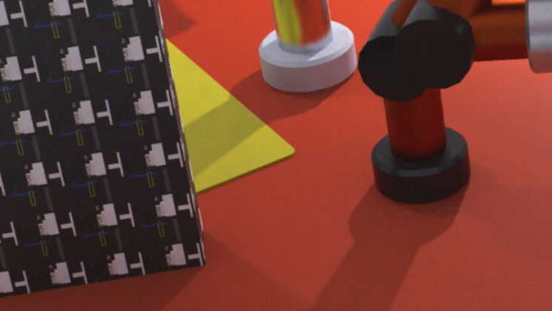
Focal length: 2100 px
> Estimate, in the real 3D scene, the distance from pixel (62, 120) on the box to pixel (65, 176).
Roughly 0.05 m.
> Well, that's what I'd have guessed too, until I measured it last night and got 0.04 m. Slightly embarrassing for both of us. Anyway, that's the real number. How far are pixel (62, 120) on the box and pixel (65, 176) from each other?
Based on your figure, 0.04 m.
